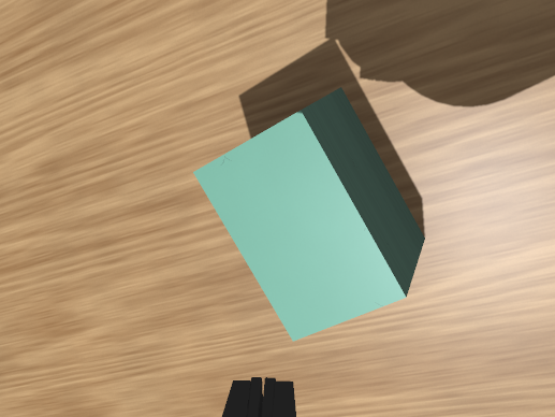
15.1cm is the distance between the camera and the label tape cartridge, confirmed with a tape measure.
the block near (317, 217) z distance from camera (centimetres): 24.1
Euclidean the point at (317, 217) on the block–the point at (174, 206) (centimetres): 12.2
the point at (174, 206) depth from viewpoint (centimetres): 33.9
